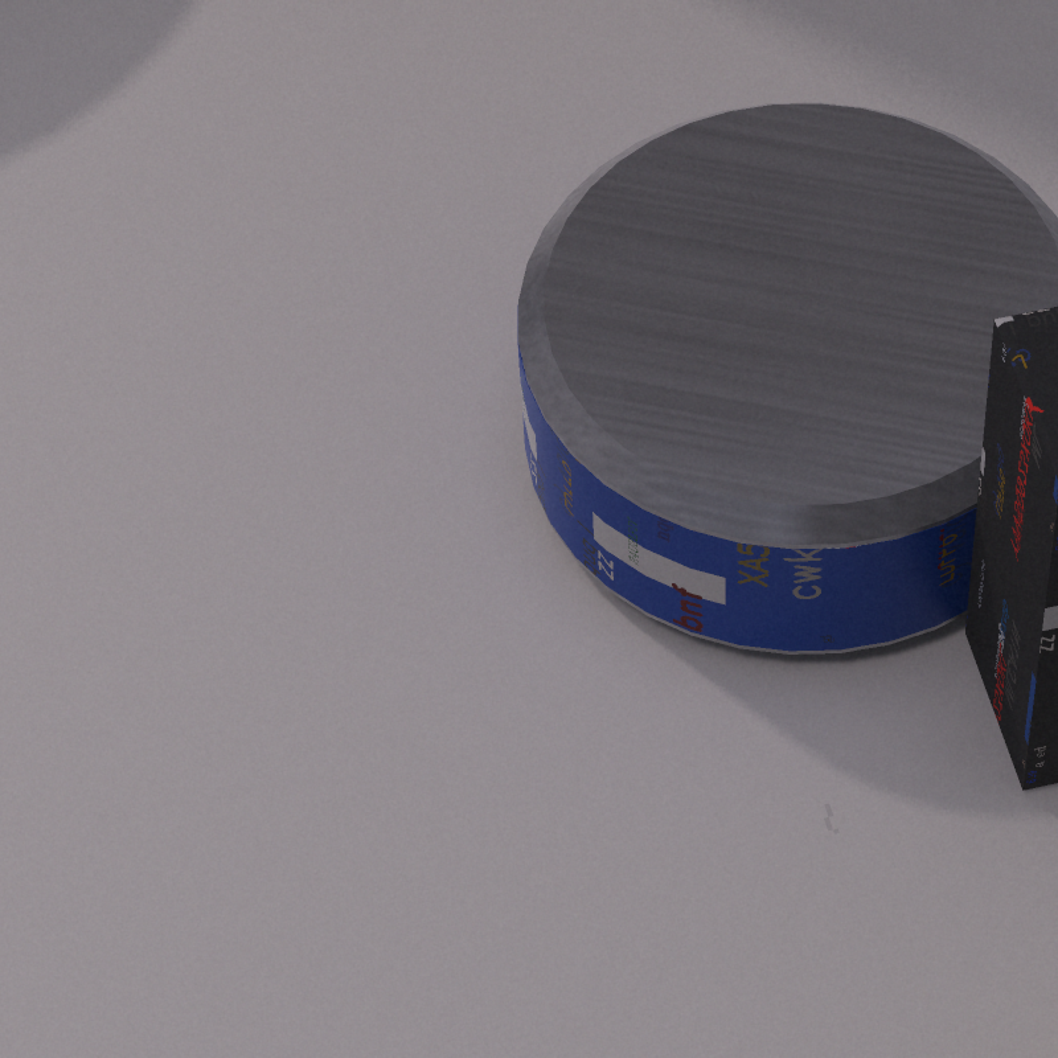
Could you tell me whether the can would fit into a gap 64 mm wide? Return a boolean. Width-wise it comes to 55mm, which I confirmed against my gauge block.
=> true
